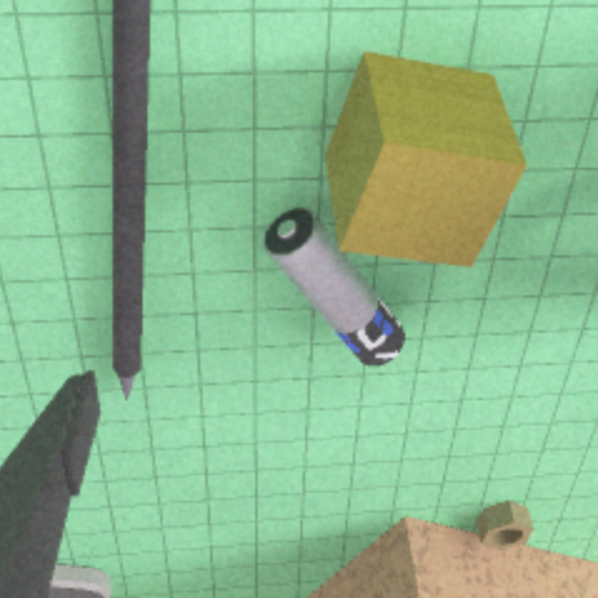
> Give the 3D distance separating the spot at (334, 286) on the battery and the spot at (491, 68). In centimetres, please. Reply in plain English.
Measured in 3D, the distance from the spot at (334, 286) on the battery to the spot at (491, 68) is 6.3 cm.
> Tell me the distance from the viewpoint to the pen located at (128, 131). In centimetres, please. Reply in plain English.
Seen from the camera, the pen located at (128, 131) lies at a depth of 20.5 cm.
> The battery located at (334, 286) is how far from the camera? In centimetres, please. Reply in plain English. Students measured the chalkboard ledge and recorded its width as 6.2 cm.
The depth of the battery located at (334, 286) is 23.7 cm.
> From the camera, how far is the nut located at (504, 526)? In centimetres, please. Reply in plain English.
Seen from the camera, the nut located at (504, 526) lies at a depth of 34.5 cm.
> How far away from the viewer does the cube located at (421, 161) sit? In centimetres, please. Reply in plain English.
Measured from the camera, the cube located at (421, 161) is 18.8 cm away.
